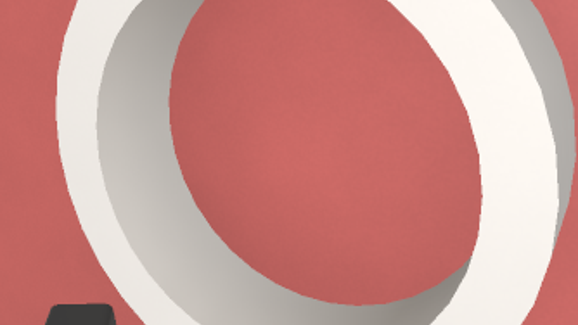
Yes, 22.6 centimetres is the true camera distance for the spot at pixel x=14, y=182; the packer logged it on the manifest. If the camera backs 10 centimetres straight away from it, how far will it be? 32.6 centimetres
